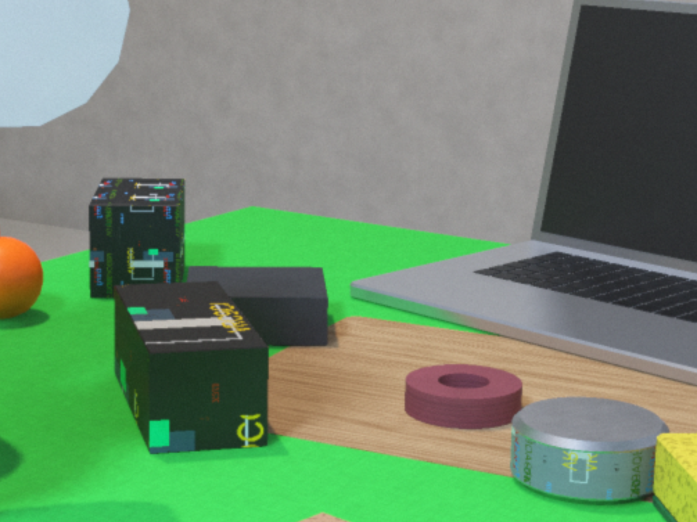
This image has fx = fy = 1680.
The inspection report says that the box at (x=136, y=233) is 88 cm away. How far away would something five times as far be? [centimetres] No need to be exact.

440 cm

